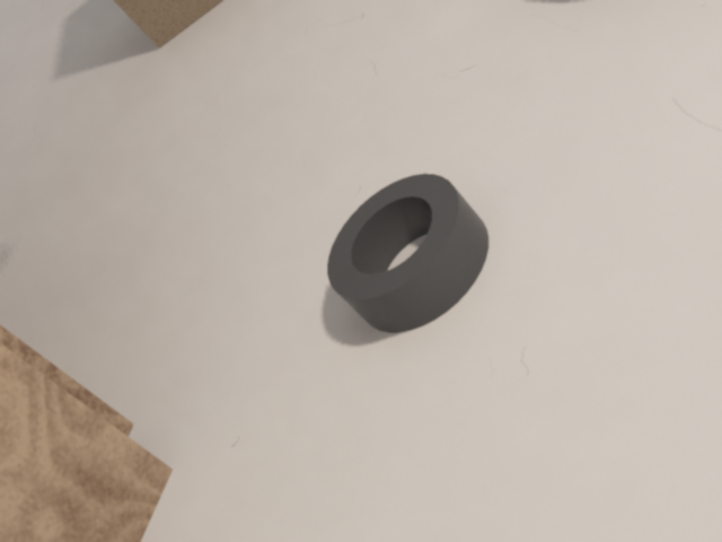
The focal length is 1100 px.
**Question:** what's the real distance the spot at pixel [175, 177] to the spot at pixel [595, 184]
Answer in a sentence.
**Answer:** A string stretched from the spot at pixel [175, 177] to the spot at pixel [595, 184] would measure 244mm.

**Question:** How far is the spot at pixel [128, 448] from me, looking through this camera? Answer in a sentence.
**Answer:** The spot at pixel [128, 448] has a depth from the camera of 373mm.

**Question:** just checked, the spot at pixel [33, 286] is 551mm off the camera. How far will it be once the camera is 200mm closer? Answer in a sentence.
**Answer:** That would be 351mm.

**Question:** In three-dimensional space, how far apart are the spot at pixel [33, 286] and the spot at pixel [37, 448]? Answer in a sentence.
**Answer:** As the crow flies, the spot at pixel [33, 286] to the spot at pixel [37, 448] is 217mm.

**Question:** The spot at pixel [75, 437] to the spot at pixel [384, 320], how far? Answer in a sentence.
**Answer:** A straight line from the spot at pixel [75, 437] to the spot at pixel [384, 320] would be 108mm long.

